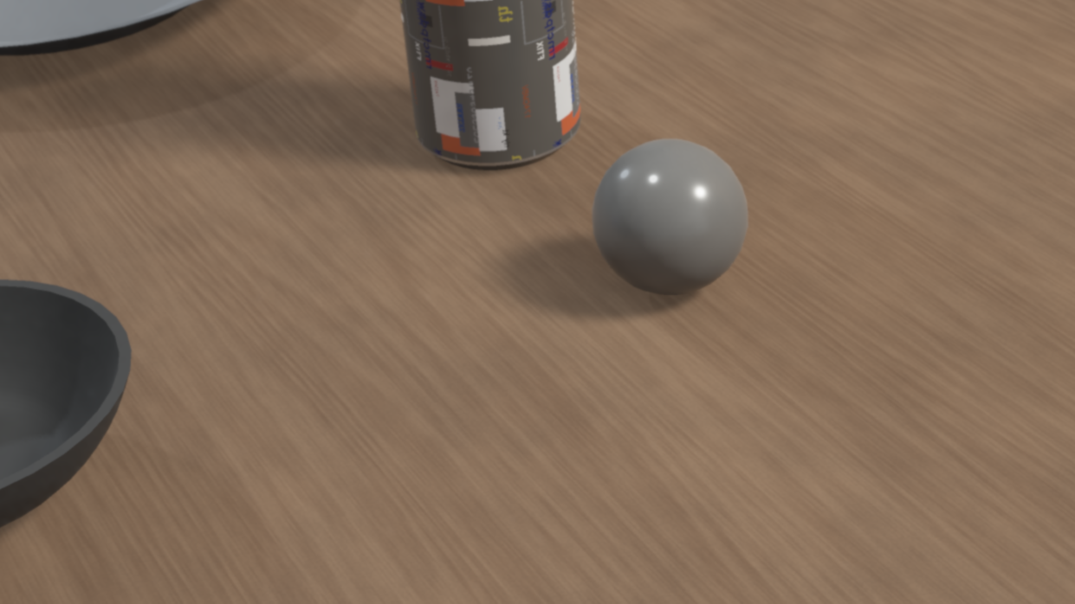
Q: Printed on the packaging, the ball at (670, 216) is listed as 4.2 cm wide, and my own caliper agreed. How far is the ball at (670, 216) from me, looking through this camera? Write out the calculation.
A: Actual size = 4.2 cm (from the question)
Edges: (615, 272), (724, 163)
Size in the image = √((724 − 615)² + (272 − 163)²) = 154 px
Focal length ≈ 1850 px
Distance = focal length × actual size ÷ size in the image = 1850 × 4.2 ÷ 154 = 50.5 cm
